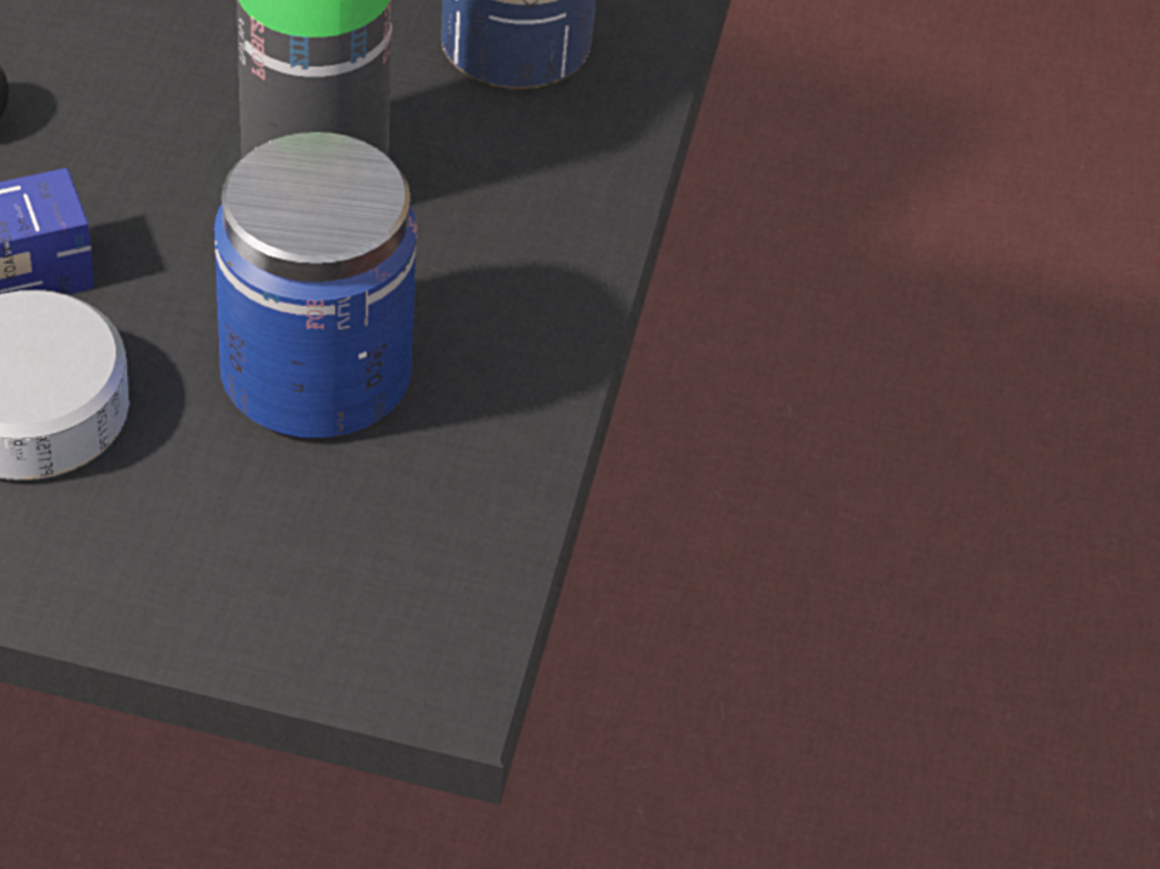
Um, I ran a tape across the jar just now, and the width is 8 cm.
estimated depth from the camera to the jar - 103 cm
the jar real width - 8 cm
